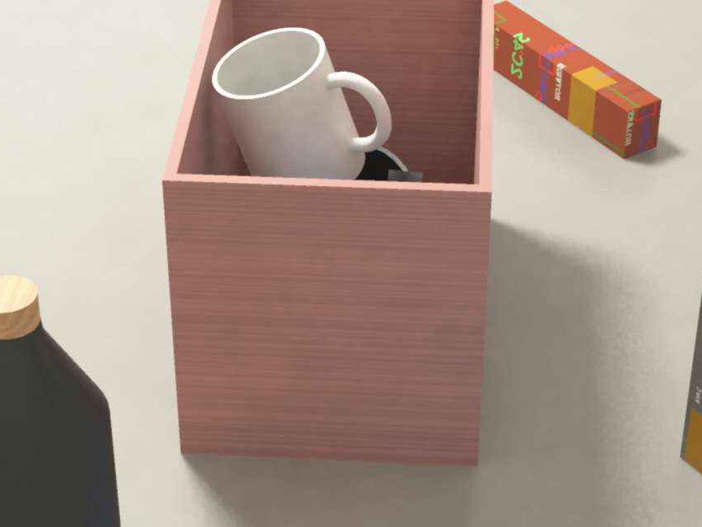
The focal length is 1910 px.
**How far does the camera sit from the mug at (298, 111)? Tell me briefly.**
Relative to the camera, the mug at (298, 111) sits at a depth of 1.26 metres.

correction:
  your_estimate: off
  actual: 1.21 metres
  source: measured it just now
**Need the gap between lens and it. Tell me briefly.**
The z-distance from the camera to the mug at (298, 111) is 1.21 metres.

